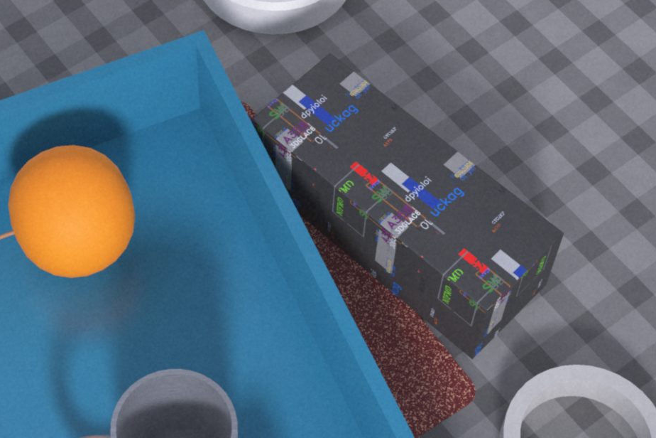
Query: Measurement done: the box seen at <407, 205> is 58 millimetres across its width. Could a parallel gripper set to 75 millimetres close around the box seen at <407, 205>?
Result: Yes.
